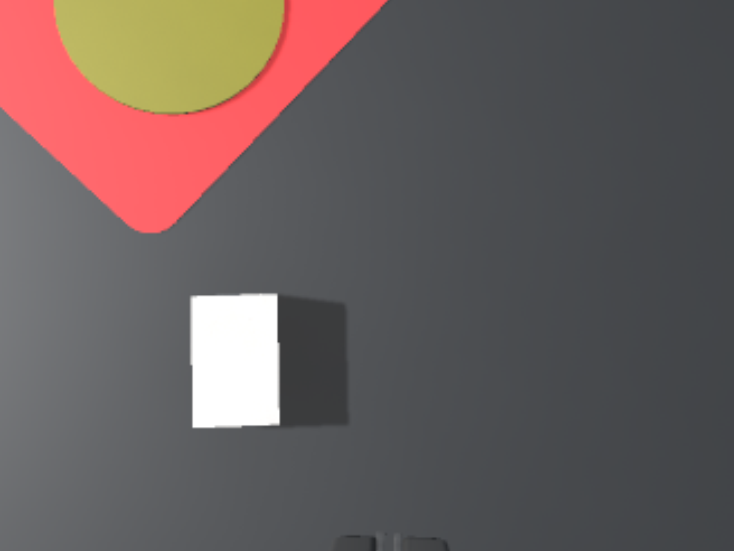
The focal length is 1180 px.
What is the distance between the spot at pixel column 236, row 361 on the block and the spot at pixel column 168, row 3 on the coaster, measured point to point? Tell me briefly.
Somewhere around 13.9 centimeters.

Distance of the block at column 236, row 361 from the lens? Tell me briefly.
Somewhere near 40.5 centimeters.

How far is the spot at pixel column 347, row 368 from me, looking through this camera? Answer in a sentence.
The spot at pixel column 347, row 368 sits about 45 centimeters away.

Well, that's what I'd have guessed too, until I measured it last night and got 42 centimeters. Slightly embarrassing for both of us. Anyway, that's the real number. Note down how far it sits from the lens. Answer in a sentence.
I'll go with the given 42 centimeters.

